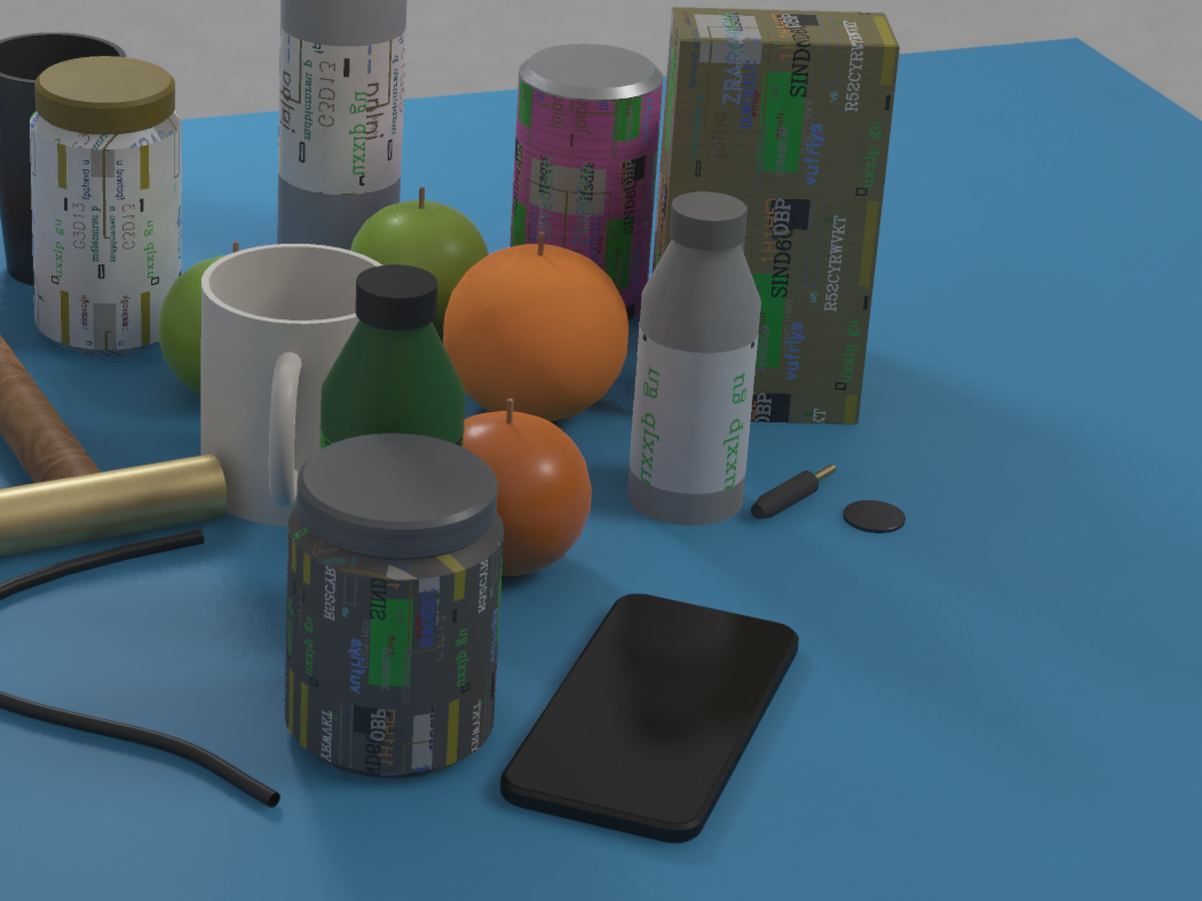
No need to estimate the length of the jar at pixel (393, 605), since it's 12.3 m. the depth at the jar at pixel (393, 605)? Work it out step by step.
12.3 m can't be right, so I'll go by the picture.
True size ≈ 12.3 cm
Opposite edges: (390, 777), (397, 434)
Size in pixels = √((397 - 390)² + (777 - 434)²) = 343 px
Focal length ≈ 3120 px
Depth = focal length × true size / size in pixels = 3120 × 12.3 / 343 = 111.9 cm
